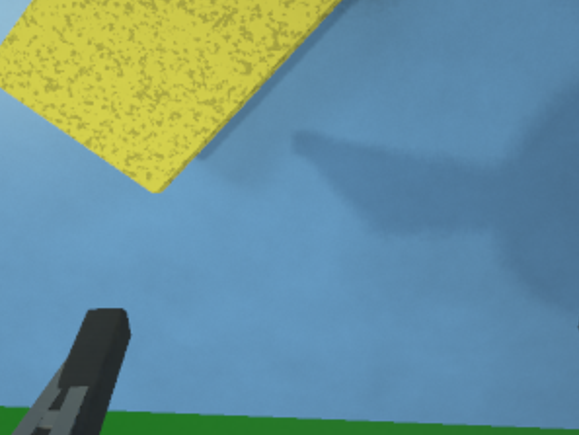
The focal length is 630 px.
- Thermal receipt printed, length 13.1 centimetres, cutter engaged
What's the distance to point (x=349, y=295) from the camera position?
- 27.2 centimetres
